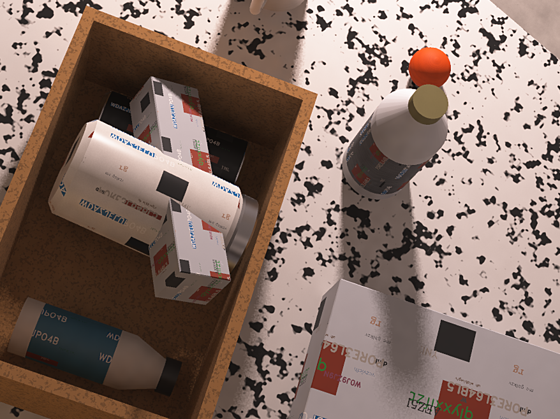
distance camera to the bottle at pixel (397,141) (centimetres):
98.9
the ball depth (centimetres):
111.1
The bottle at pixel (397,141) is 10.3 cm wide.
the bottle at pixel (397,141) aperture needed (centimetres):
10.3
